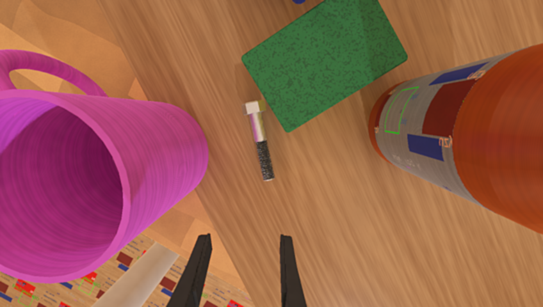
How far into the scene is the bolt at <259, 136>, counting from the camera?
Roughly 19.5cm.
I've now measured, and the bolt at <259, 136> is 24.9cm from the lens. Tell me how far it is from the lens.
24.9cm.
